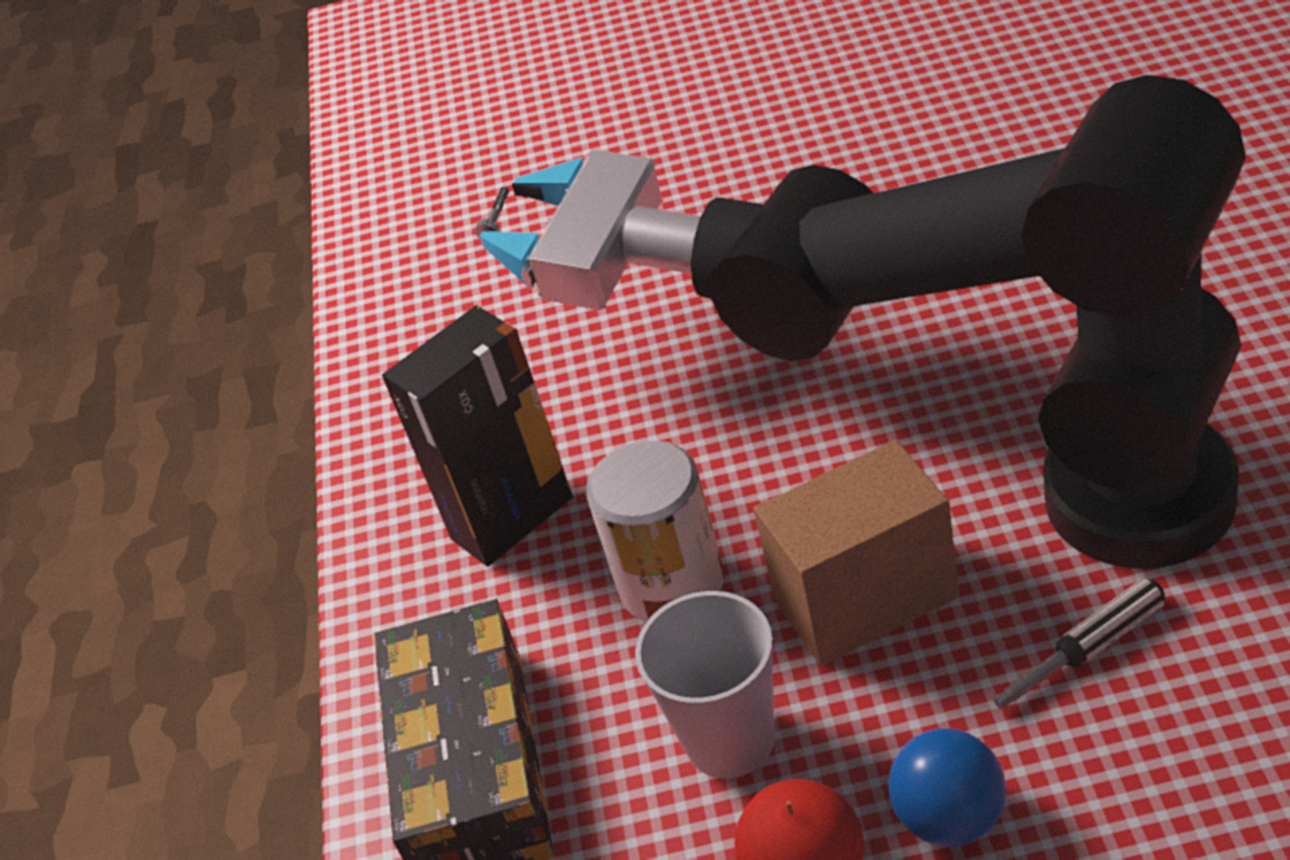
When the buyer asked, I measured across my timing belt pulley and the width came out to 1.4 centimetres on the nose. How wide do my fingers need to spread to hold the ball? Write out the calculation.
Distance from the camera ~ 95.7 cm
Edge pixels: (906, 745), (989, 829)
Size in pixels = sqrt((989 - 906)**2 + (829 - 745)**2) = 118 px
Focal length ~ 1690 px
True size = distance from the camera * size in pixels / focal length = 95.7 * 118 / 1690 = 6.7 cm
